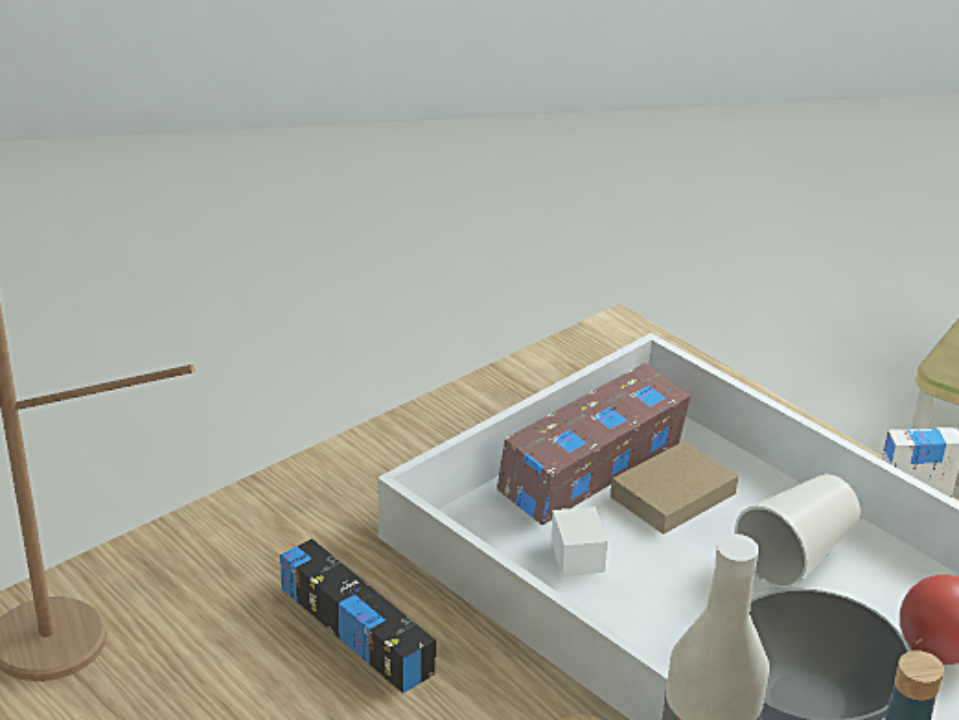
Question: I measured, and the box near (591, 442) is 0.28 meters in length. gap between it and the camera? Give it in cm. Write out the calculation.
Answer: Physical span = 28.0 cm (from the question)
Edge pixels: (503, 494), (678, 389)
Span in pixels = √((678 − 503)² + (494 − 389)²) = 204 px
Focal length ≈ 1660 px
Depth = focal length × physical span ÷ span in pixels = 1660 × 28.0 ÷ 204 = 227.8 cm
